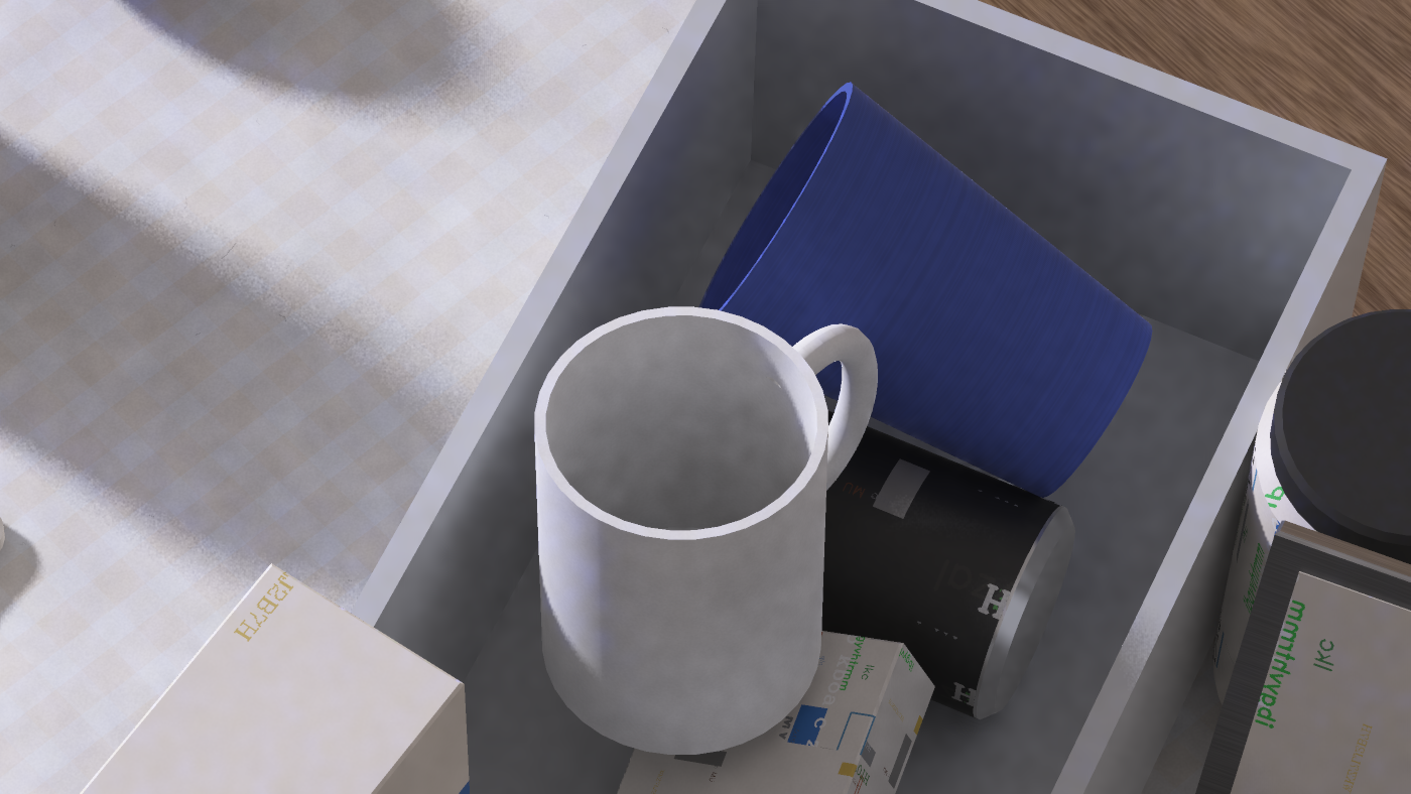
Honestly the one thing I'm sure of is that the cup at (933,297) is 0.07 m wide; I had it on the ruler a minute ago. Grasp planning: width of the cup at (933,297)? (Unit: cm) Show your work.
Actual span ≈ 7.0 cm (from the question)
No estimate is needed, so the answer is 7.0 cm.
